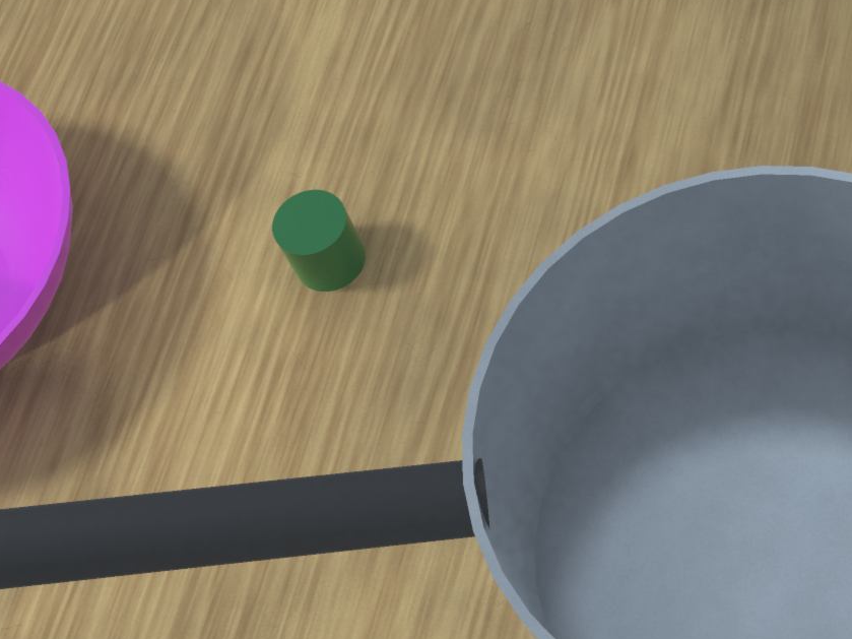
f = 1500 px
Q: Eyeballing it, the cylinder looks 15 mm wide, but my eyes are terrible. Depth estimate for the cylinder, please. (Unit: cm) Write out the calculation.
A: Physical span ≈ 2.7 cm
Endpoints: (285, 257), (352, 224)
Span in the image = √((352 - 285)² + (257 - 224)²) = 75 px
Depth = focal length · physical span / span in the image = 1500 · 2.7 / 75 = 54.0 cm
